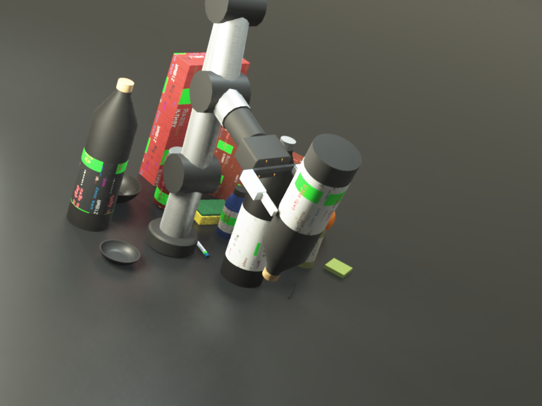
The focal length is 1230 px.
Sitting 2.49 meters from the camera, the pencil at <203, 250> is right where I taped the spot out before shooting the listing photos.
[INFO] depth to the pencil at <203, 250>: 2.49 meters
